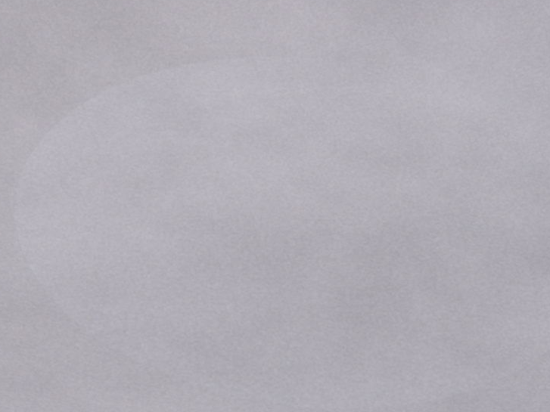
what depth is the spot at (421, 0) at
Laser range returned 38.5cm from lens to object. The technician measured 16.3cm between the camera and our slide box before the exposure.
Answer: 38.5cm
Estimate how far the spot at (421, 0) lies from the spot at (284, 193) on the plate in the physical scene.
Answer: about 7.9cm
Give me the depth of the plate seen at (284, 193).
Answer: about 33.1cm
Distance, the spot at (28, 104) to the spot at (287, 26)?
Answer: about 7cm
